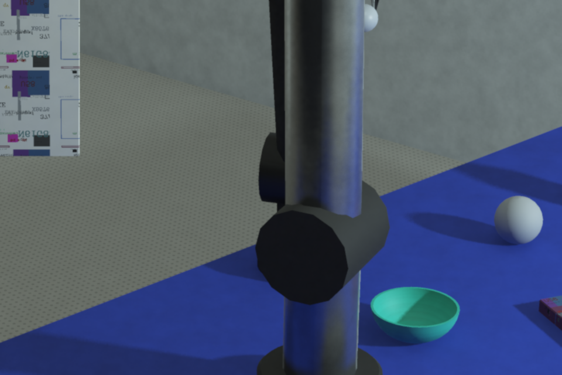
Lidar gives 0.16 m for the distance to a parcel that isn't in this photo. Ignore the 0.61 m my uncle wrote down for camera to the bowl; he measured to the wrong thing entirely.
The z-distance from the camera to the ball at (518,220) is 2.26 m.
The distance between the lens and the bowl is 2.09 m.
